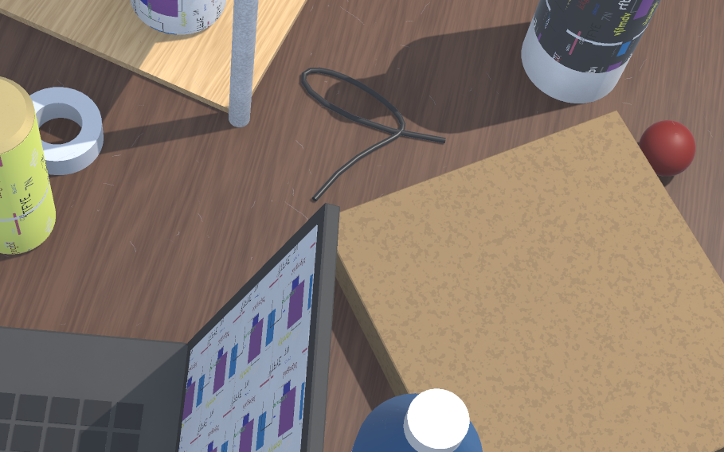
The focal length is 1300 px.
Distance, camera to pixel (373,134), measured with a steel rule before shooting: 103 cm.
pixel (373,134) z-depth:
103 cm.
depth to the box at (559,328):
93 cm.
